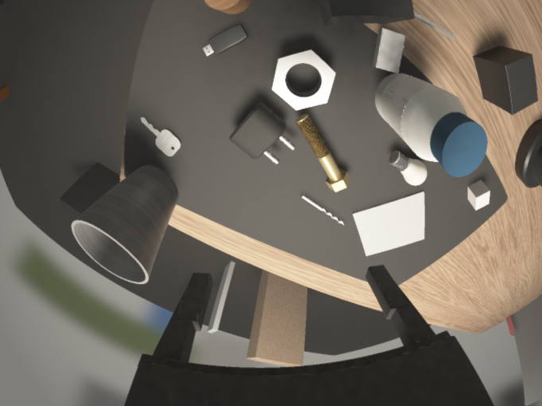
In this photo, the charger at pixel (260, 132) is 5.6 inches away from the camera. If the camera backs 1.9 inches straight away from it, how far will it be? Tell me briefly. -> It works out to 7.5 inches.
